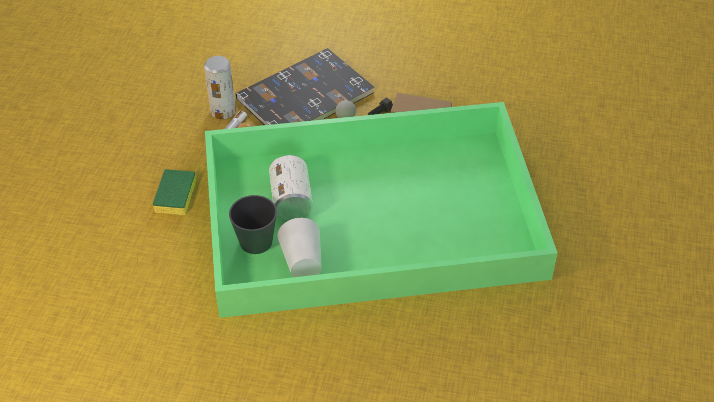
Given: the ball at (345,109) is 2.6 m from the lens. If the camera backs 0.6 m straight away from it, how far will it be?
3.2 m

